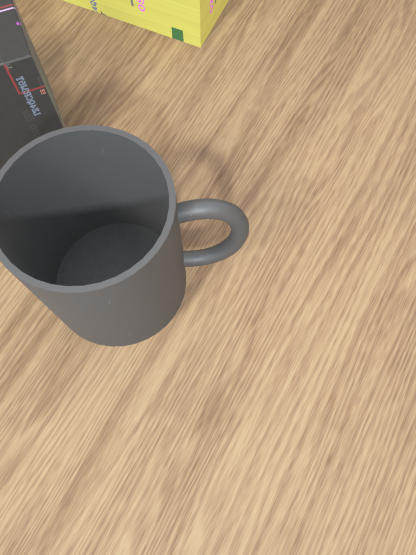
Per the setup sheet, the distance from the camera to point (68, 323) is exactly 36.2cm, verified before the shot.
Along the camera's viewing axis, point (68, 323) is 36.2cm out.
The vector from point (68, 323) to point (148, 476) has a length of 13.1cm.
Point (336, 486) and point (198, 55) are 43.6cm apart.
